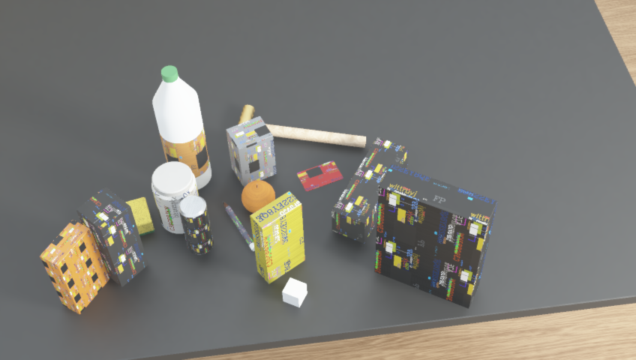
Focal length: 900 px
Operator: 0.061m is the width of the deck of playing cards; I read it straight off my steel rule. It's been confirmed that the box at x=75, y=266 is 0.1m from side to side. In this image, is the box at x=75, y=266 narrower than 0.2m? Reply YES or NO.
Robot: YES
